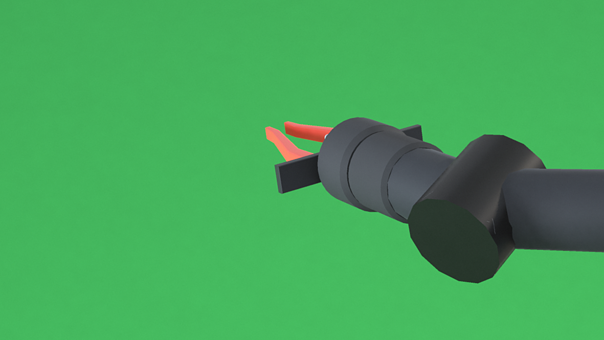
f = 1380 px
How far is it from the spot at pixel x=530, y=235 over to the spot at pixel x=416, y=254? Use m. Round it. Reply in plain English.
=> Measured in 3D, the distance from the spot at pixel x=530, y=235 to the spot at pixel x=416, y=254 is 1.95 m.
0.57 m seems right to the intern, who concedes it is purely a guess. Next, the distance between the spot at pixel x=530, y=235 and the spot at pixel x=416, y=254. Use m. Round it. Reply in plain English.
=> Measured in 3D, the distance from the spot at pixel x=530, y=235 to the spot at pixel x=416, y=254 is 1.95 m.
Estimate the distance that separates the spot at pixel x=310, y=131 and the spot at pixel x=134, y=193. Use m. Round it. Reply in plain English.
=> The straight-line distance between the spot at pixel x=310, y=131 and the spot at pixel x=134, y=193 is 1.87 m.
